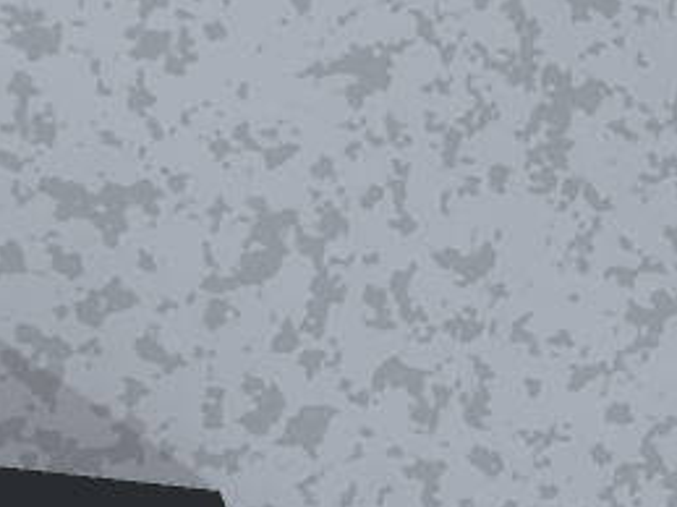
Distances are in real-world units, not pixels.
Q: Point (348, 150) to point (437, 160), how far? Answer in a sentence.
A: The vector from point (348, 150) to point (437, 160) has a length of 1 cm.
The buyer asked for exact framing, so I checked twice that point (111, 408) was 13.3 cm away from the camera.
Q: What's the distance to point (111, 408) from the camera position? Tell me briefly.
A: The range from the camera to point (111, 408) is 13.3 cm.
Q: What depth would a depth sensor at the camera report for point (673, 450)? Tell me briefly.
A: The distance between the lens and point (673, 450) is 14.7 cm.
